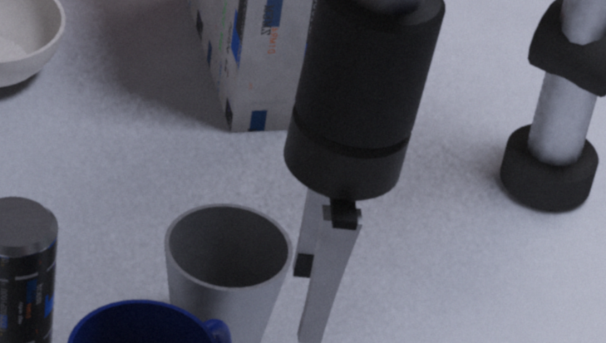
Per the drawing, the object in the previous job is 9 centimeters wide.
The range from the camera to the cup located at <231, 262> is 126.2 centimeters.
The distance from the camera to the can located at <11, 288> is 112.6 centimeters.
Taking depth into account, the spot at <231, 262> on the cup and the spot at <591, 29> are 29.9 centimeters apart.
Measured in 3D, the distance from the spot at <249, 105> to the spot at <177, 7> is 16.9 centimeters.
